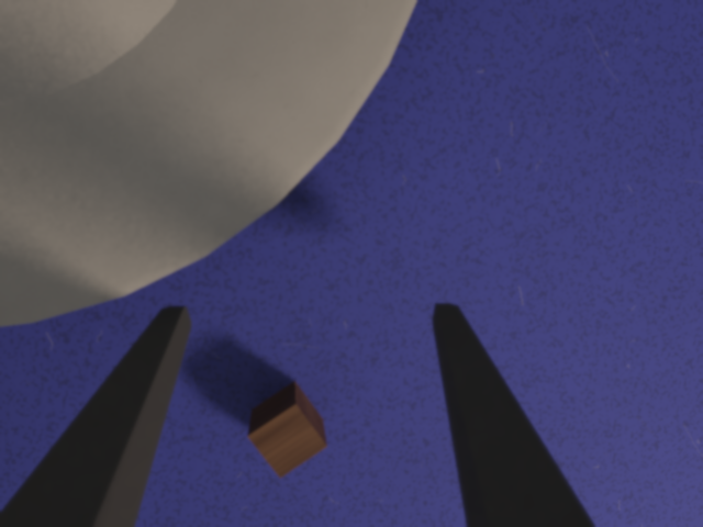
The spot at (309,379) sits 151 mm from the camera.
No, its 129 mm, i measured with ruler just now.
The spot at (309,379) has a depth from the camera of 129 mm.
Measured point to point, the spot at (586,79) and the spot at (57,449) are 151 mm apart.
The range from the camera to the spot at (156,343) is 96 mm.
